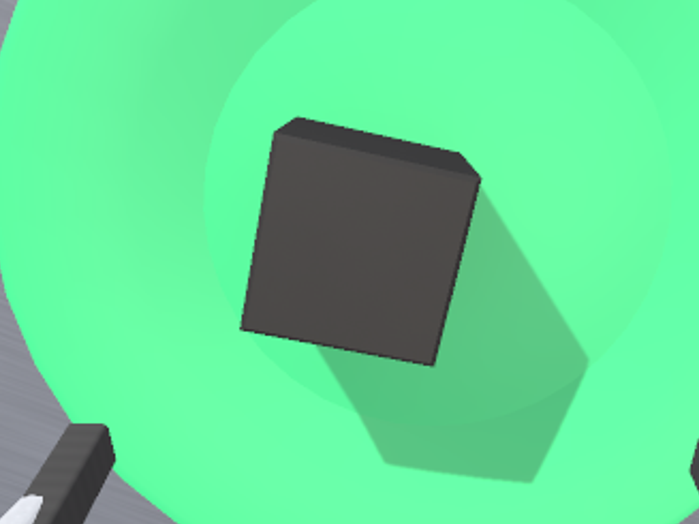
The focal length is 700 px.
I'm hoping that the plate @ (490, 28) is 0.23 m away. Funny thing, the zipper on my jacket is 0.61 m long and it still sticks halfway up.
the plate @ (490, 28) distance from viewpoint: 0.19 m.
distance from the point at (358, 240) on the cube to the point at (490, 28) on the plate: 0.08 m.
